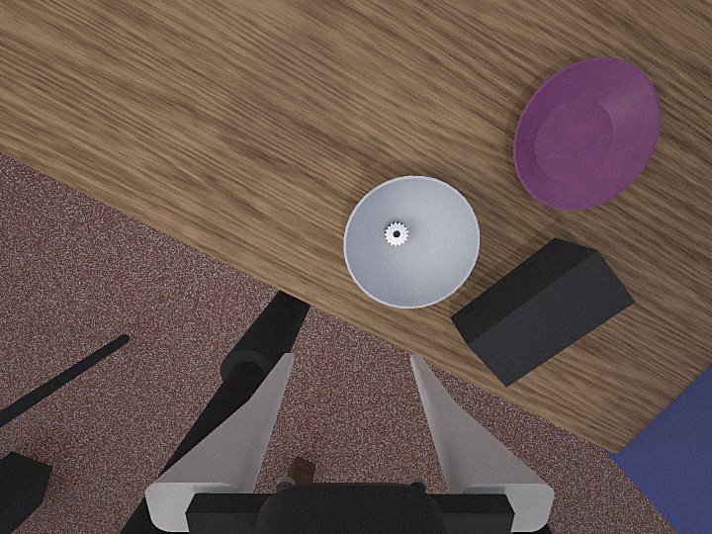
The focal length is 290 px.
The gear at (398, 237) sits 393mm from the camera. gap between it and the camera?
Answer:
393mm
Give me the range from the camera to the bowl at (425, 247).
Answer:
approx. 411mm
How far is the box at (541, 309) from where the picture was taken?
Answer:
approx. 352mm
